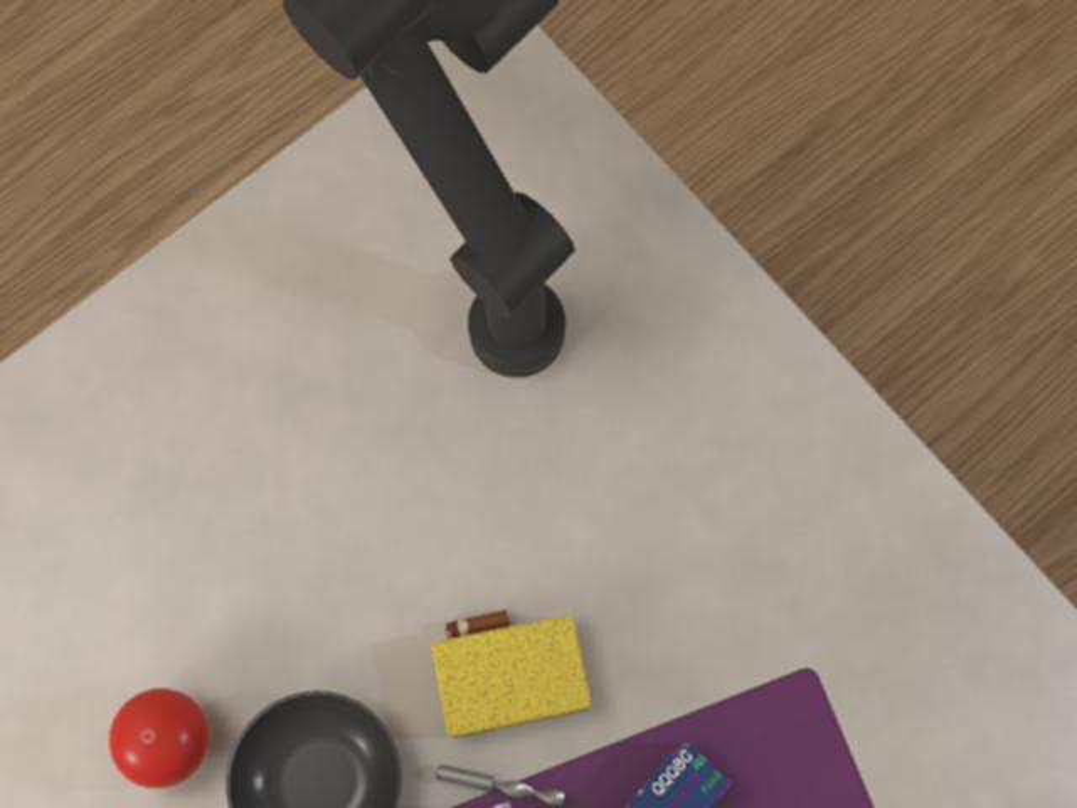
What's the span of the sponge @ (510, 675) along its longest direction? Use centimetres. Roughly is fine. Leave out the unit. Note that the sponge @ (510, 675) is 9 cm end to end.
9
